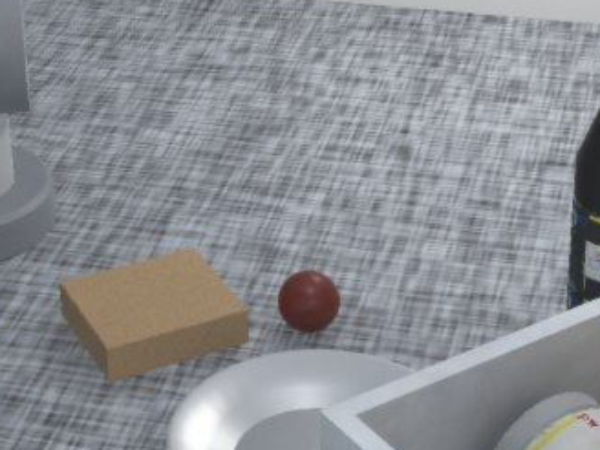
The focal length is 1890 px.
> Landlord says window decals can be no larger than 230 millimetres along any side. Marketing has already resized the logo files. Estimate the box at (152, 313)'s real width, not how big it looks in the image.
roughly 99 millimetres
